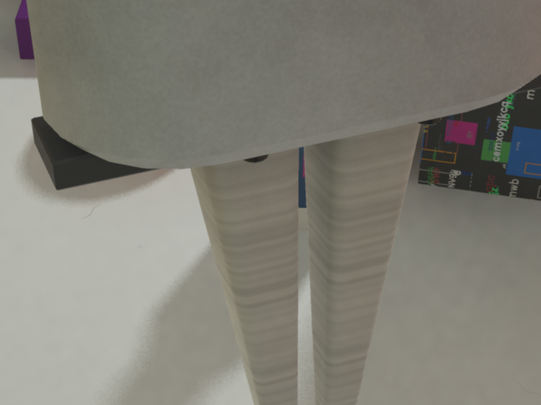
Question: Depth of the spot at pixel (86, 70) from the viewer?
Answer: Approx. 7.6 inches.

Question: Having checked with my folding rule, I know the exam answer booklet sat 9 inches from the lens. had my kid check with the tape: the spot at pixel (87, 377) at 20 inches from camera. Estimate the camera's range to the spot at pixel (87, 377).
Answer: 20 inches.

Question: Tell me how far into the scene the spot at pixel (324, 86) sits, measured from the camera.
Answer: Approx. 7.7 inches.

